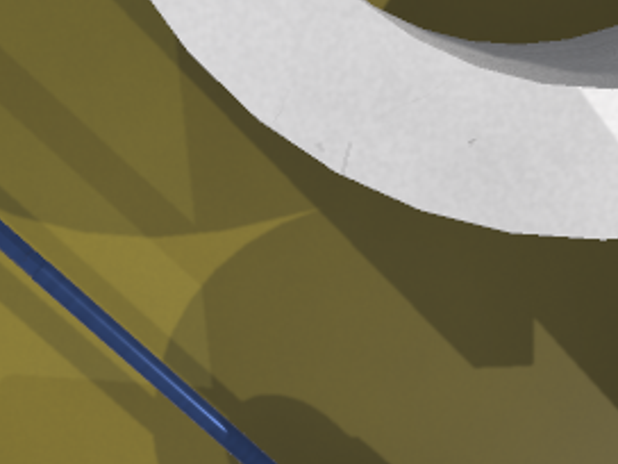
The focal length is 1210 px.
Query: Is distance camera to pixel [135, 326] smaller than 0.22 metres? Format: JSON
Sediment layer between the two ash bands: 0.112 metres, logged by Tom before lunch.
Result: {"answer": true}
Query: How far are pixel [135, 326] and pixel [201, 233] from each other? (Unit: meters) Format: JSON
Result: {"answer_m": 0.017}
